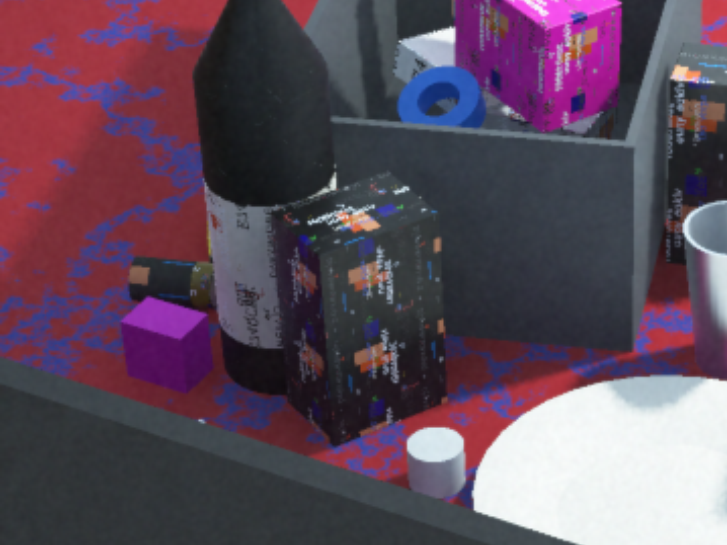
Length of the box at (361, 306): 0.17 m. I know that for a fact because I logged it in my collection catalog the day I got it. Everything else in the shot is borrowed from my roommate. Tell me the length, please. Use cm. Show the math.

Physical size = 17.0 cm, as given
No estimate is needed, so the answer is 17.0 cm.
